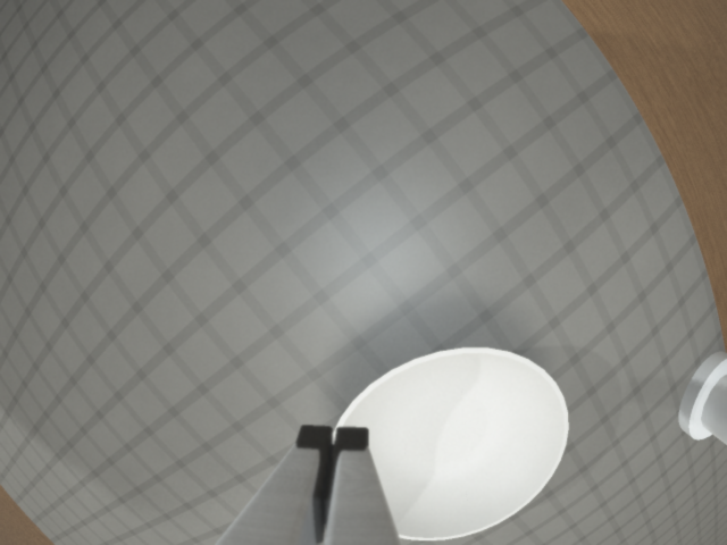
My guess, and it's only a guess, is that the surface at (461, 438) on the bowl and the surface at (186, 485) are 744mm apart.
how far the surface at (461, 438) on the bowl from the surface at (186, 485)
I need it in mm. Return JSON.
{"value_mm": 228}

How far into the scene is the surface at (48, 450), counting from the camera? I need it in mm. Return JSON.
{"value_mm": 253}

